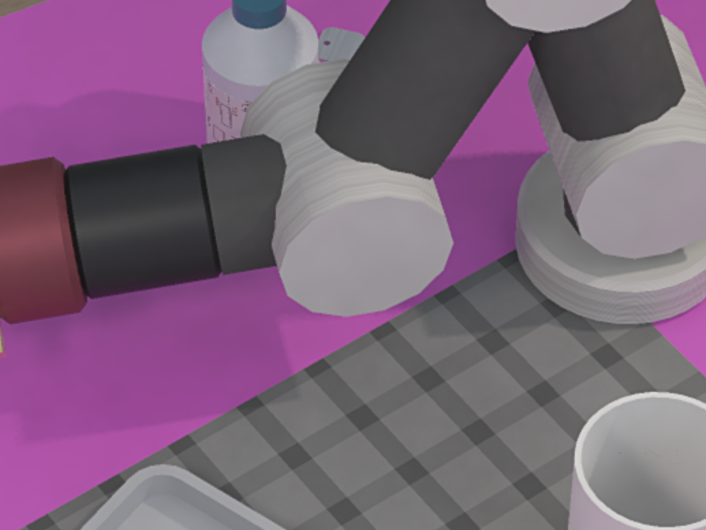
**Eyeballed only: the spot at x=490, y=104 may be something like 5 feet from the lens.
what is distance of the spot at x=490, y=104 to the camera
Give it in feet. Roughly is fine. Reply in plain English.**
It's 6 feet away.

